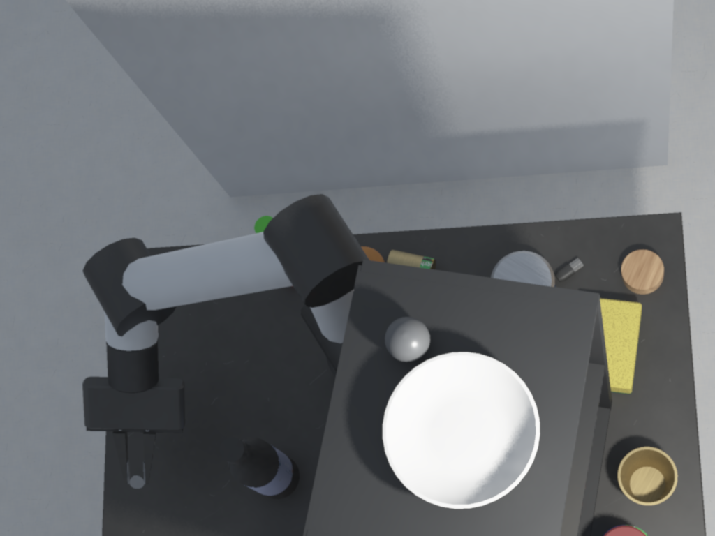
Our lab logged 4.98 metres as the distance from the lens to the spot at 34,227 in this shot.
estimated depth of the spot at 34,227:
4.98 metres
